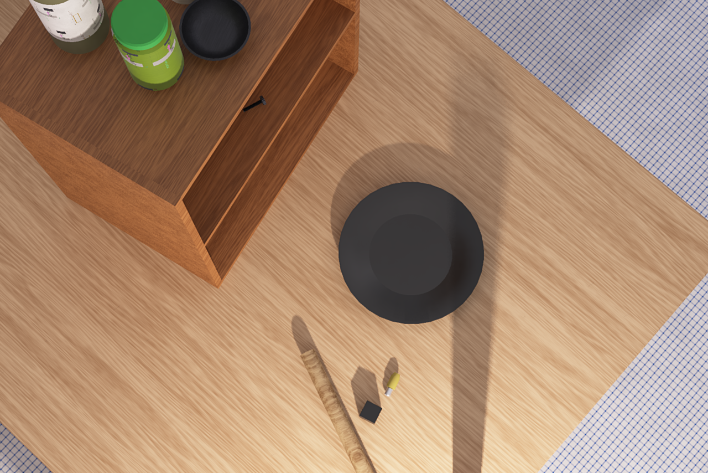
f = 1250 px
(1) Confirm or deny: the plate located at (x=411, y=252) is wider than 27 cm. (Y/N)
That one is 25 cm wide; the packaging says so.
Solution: N
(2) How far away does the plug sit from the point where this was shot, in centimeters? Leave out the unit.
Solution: 212
